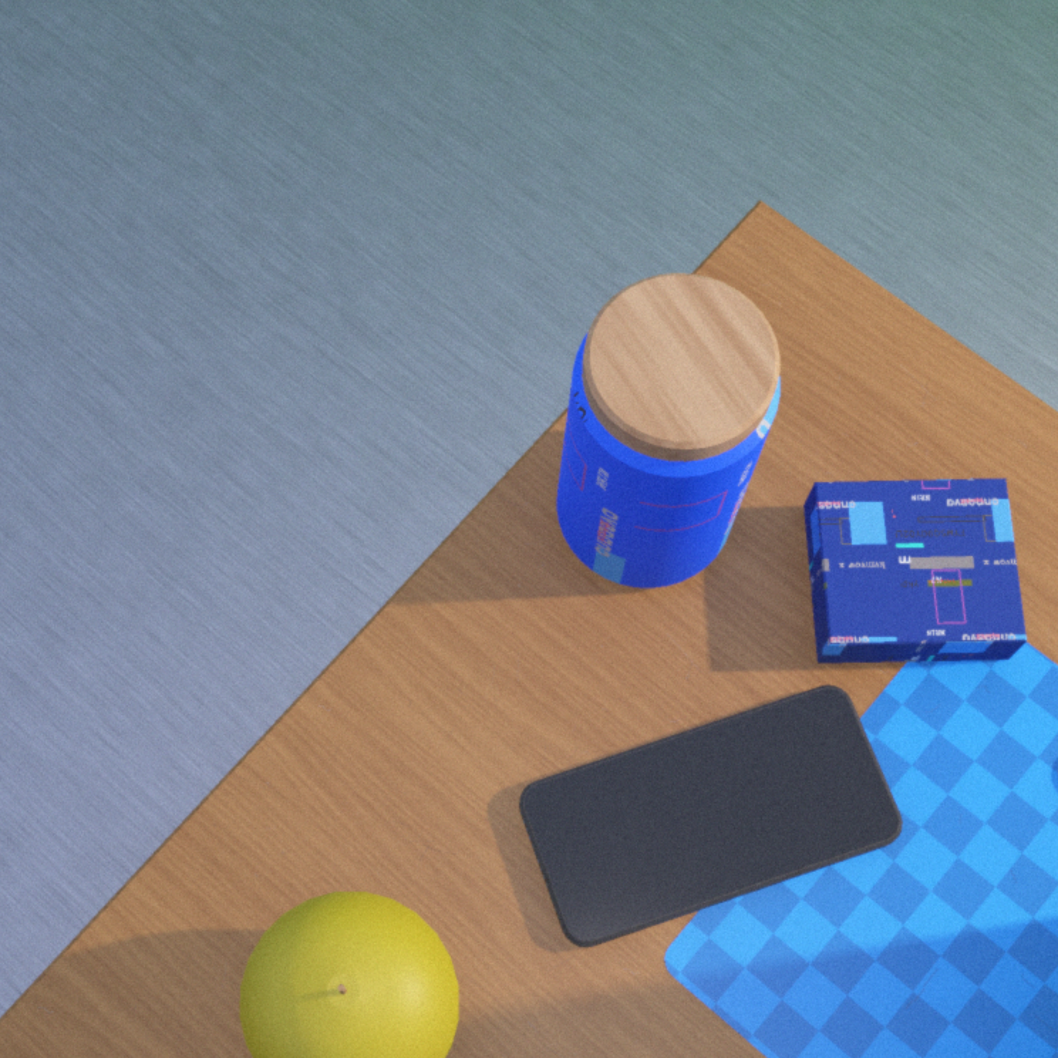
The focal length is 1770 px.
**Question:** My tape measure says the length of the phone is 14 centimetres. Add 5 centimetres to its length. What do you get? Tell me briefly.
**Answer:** That comes to 19 centimetres.

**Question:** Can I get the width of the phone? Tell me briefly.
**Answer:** 6.8 centimetres wide.

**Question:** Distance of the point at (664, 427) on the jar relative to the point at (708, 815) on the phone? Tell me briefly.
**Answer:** I get 17.3 centimetres.

